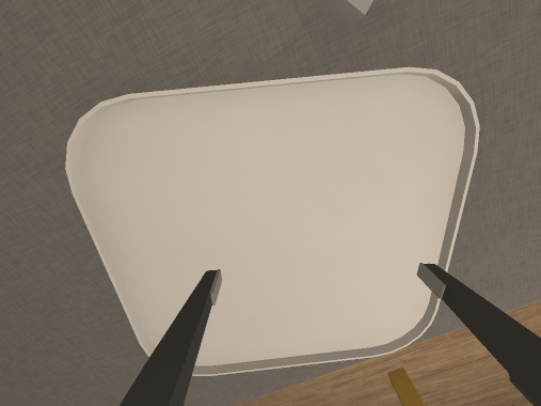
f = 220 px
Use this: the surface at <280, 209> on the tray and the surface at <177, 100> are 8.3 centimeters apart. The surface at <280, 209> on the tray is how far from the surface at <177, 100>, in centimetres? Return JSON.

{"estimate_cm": 8.3}

